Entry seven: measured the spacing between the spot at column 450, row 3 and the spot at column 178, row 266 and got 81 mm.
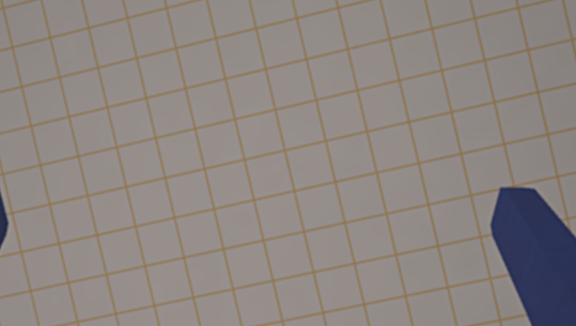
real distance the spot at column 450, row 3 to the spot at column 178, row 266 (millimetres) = 81
